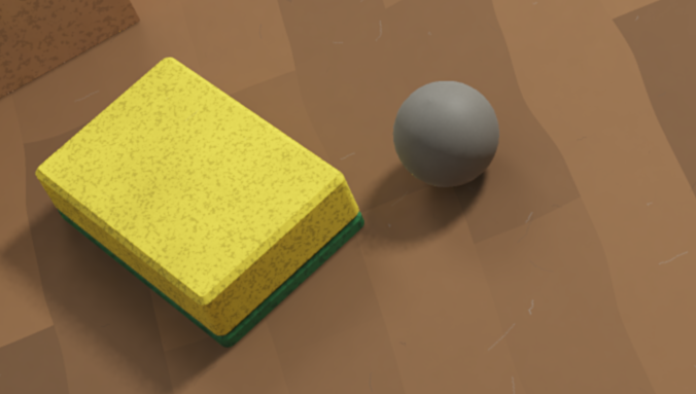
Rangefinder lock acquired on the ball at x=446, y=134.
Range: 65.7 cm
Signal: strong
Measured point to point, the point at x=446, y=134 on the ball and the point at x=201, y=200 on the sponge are 7.5 cm apart.
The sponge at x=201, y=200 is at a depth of 67.4 cm.
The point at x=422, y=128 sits 65.9 cm from the camera.
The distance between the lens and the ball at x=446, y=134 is 65.7 cm.
